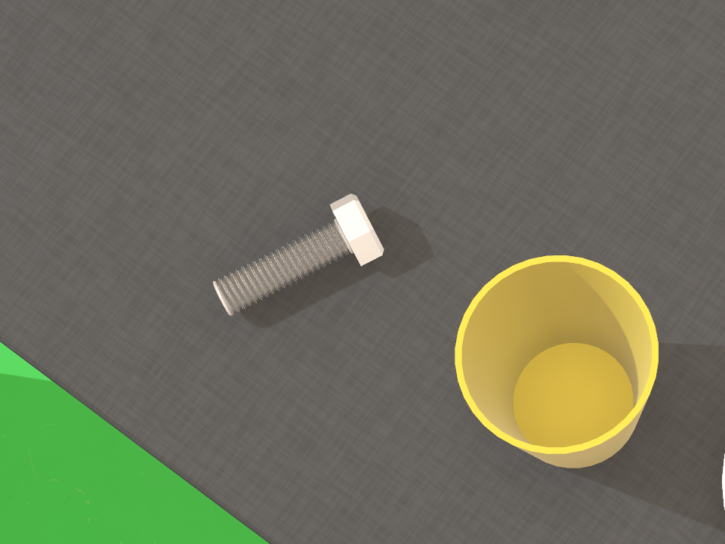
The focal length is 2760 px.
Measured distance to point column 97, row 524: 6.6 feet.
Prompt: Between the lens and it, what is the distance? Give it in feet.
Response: 6.6

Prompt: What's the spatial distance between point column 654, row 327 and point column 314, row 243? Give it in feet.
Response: 0.7

